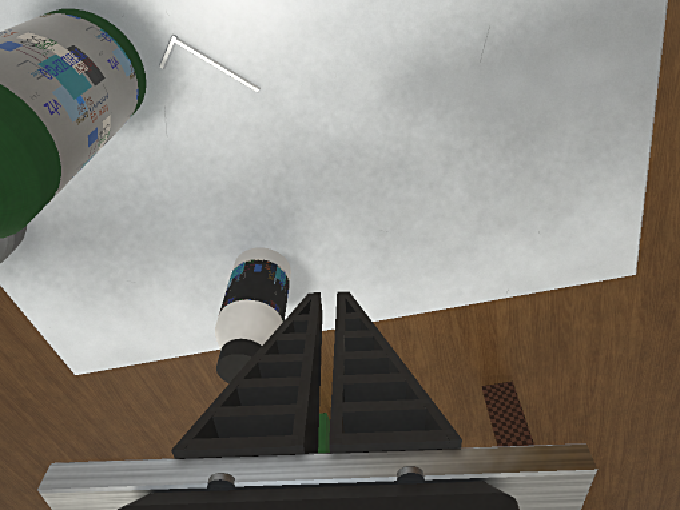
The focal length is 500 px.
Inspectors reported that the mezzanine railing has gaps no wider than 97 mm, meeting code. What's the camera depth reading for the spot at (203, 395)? 1727 mm.
